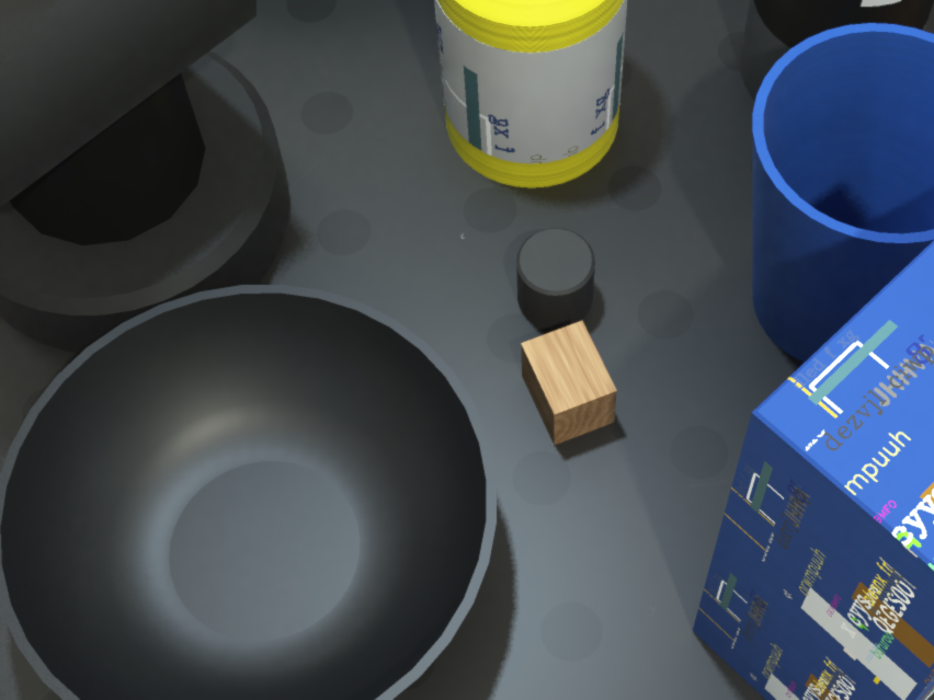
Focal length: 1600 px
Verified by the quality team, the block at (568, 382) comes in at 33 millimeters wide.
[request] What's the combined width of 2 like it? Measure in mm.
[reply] 66 millimeters
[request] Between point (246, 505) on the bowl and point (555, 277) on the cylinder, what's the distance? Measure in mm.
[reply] ~162 millimeters
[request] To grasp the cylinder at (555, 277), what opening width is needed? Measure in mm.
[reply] ~33 millimeters
